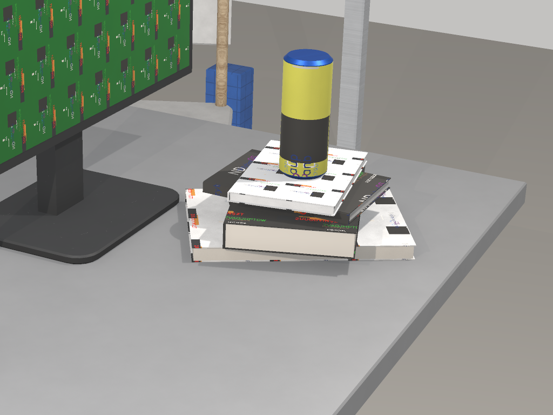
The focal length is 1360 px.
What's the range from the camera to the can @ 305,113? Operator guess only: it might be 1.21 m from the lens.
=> 1.44 m
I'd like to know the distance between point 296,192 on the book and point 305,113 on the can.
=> 0.08 m
